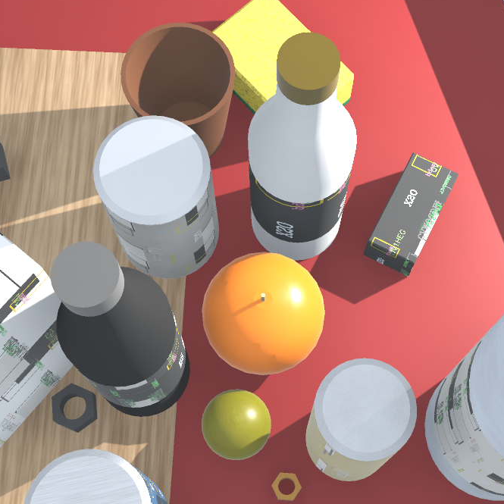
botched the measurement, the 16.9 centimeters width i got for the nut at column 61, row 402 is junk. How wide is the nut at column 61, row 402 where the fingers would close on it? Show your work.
Distance from the camera ≈ 66.1 cm
Edges: (51, 397), (97, 417)
Size in pixels = √((97 - 51)² + (417 - 397)²) = 50 px
Focal length ≈ 1060 px
Real size = distance from the camera · size in pixels / focal length = 66.1 · 50 / 1060 = 3.1 cm
